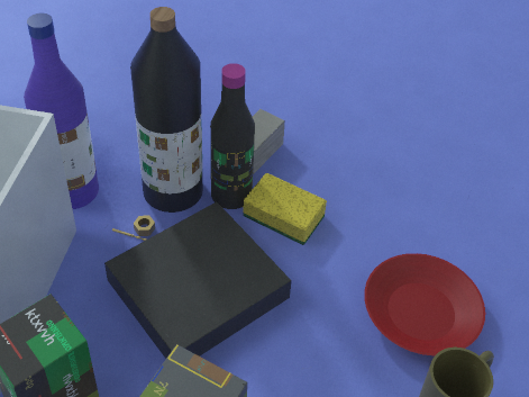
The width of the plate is 0.148 m.
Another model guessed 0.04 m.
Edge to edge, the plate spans 0.148 m.
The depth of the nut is 1.081 m.
